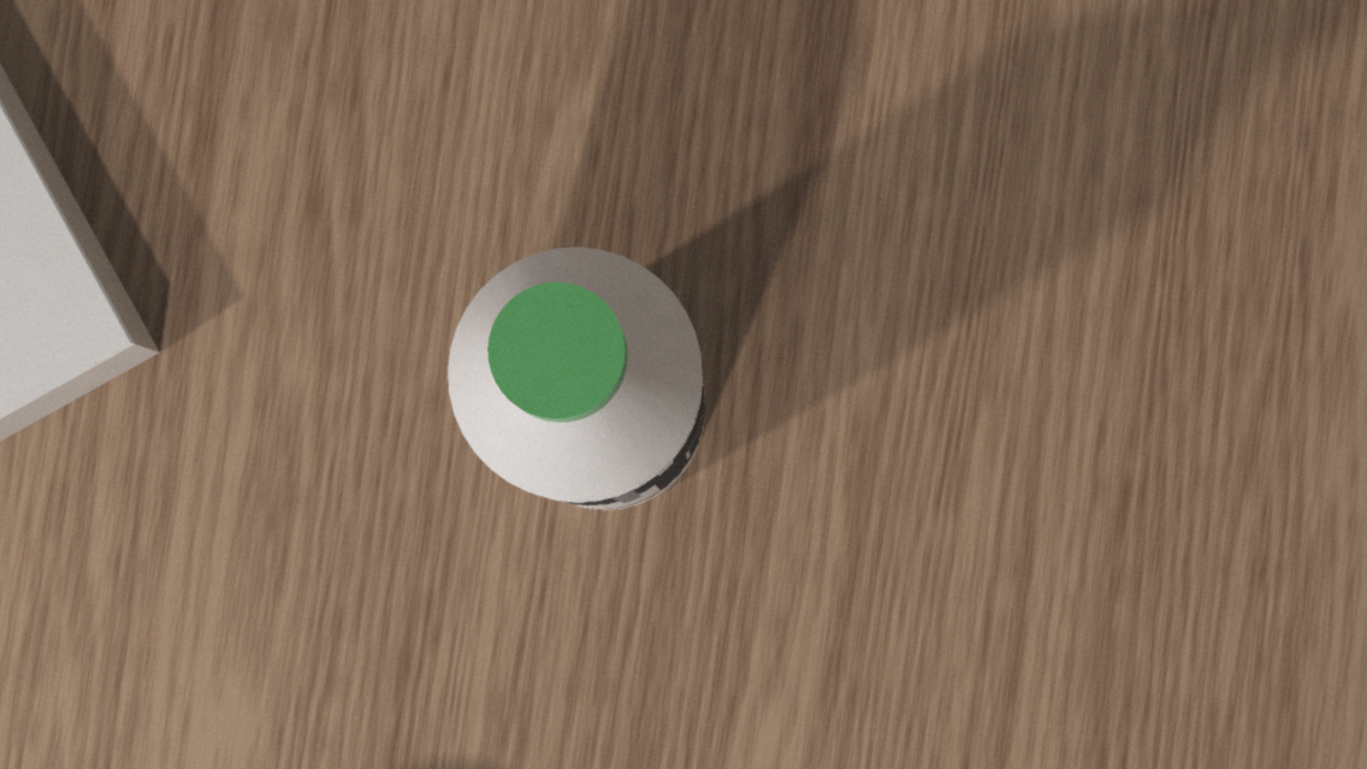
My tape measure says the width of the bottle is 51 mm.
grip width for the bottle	51 mm
